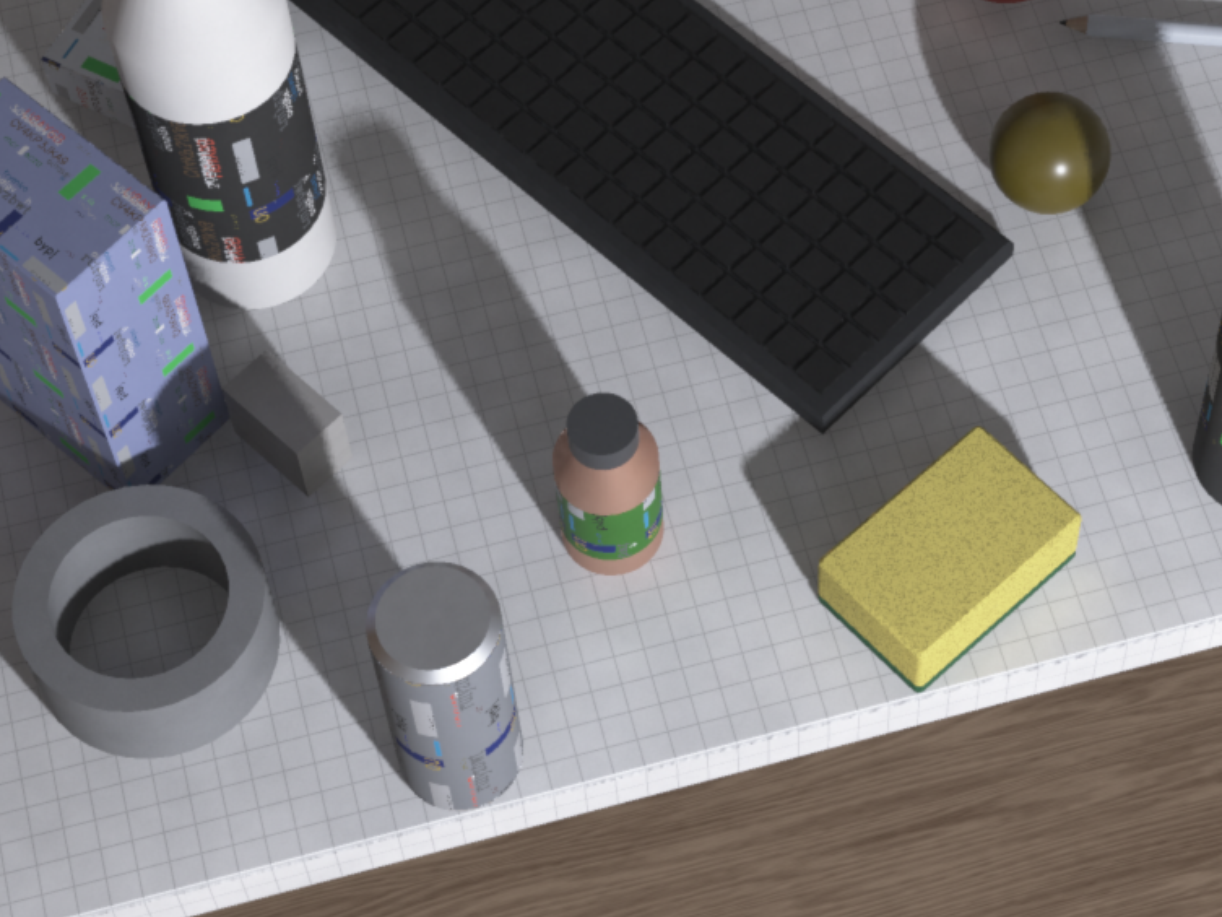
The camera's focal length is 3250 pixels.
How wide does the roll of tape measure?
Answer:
10 cm.
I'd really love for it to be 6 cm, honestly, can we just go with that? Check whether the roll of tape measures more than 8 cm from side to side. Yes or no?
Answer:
Yes.
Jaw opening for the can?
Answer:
5 cm.
